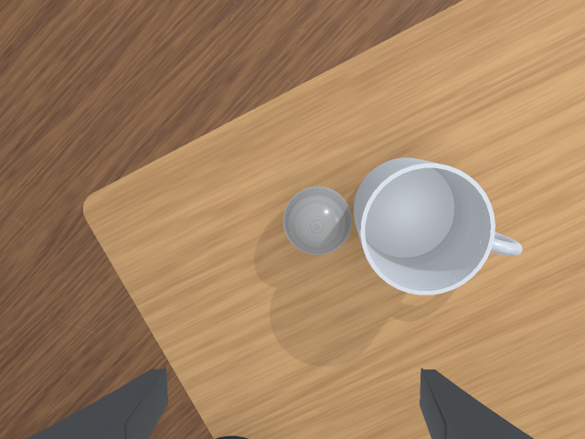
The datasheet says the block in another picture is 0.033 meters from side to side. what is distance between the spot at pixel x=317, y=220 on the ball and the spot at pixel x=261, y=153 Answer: ~0.09 meters
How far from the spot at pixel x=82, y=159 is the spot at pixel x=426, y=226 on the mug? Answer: ~0.307 meters
